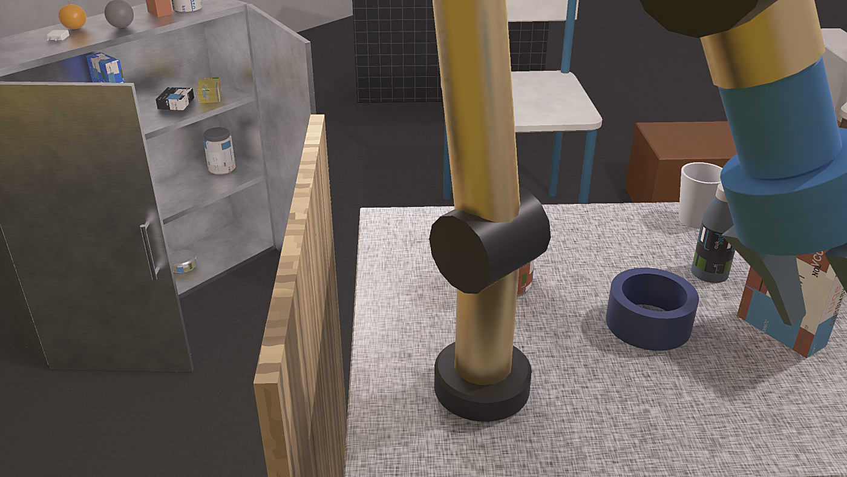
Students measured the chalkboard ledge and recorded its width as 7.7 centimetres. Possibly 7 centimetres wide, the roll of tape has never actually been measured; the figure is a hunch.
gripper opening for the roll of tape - 10 centimetres
